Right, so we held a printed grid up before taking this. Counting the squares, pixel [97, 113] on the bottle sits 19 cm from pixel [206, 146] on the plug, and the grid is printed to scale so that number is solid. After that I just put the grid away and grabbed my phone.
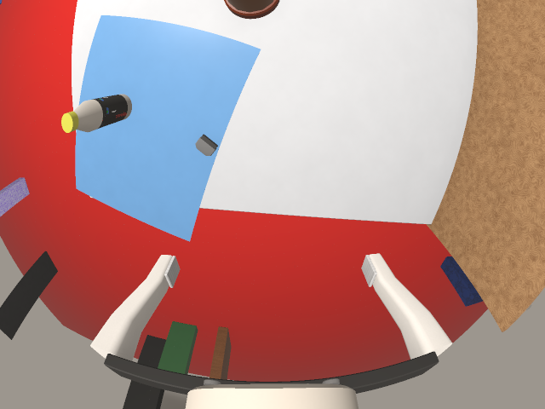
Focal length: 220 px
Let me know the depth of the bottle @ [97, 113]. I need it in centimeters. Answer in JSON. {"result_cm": 23}
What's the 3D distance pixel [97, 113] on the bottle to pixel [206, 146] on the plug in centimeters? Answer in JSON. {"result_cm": 19}
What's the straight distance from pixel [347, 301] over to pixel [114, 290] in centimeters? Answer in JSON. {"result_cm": 232}
